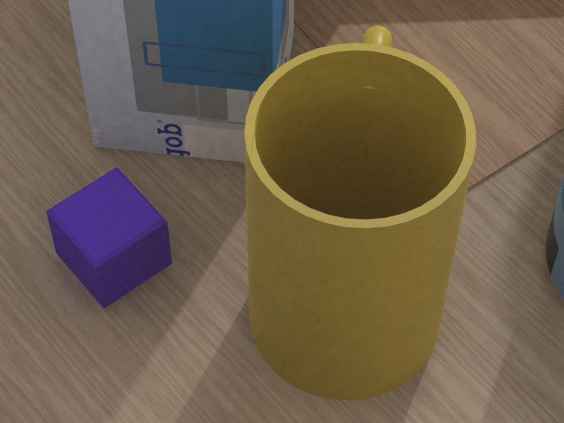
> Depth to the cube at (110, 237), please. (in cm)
About 50.2 centimeters
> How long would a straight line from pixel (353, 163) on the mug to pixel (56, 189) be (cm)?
About 12.6 centimeters
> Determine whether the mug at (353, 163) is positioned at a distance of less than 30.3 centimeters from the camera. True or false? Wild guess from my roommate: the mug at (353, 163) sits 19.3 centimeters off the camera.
False
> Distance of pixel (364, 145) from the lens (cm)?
About 48.8 centimeters
